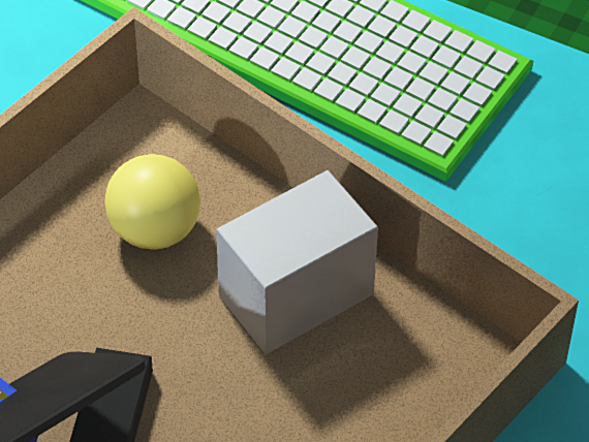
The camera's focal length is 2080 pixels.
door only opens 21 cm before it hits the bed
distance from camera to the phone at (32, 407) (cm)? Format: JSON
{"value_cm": 127}

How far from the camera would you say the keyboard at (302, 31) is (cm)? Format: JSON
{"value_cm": 159}

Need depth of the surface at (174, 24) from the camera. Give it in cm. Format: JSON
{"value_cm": 159}

